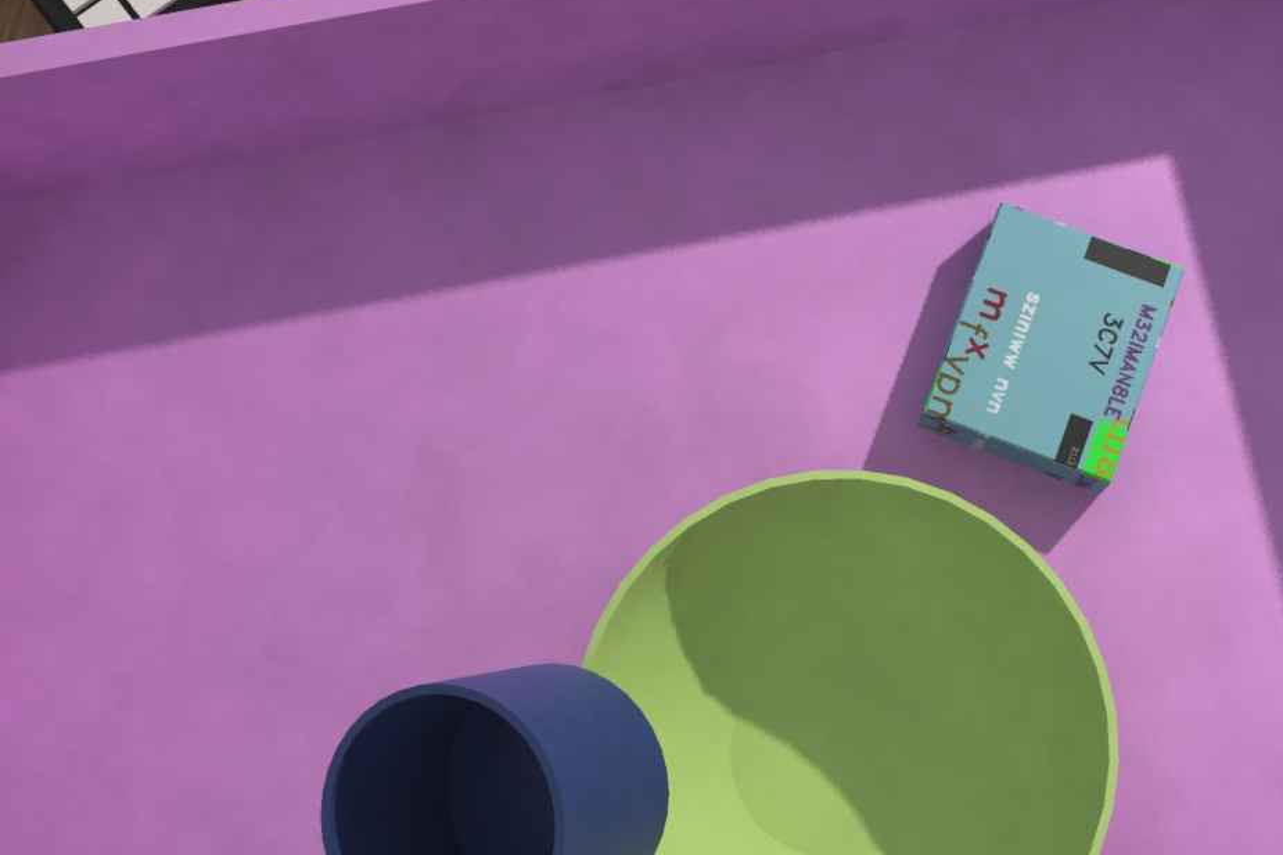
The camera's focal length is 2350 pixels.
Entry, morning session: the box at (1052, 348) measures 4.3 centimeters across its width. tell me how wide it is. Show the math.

Real size = 4.3 cm (your figure)
Answer: 4.3 cm
